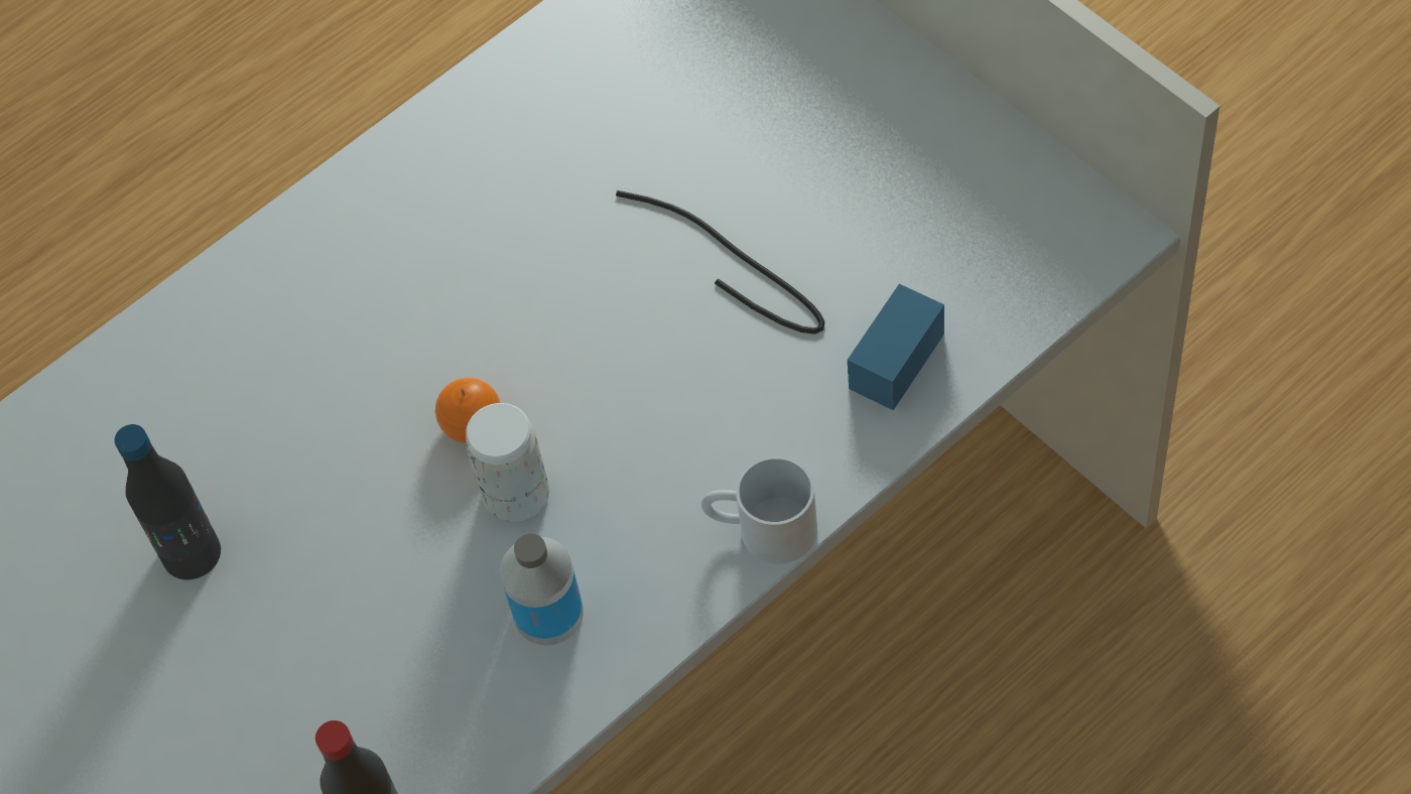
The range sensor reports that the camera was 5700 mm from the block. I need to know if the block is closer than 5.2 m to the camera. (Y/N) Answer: N
